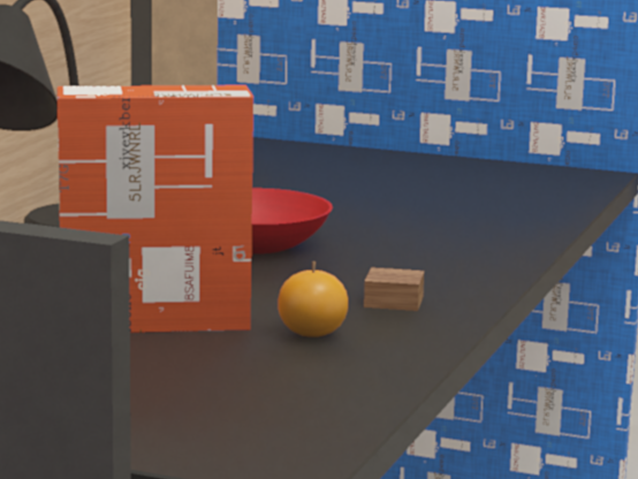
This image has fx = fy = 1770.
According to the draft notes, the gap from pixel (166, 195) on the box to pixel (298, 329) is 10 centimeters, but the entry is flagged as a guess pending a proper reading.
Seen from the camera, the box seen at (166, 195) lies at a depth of 159 centimeters.
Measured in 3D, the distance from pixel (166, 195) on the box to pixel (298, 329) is 17 centimeters.
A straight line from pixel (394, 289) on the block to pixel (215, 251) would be 20 centimeters long.
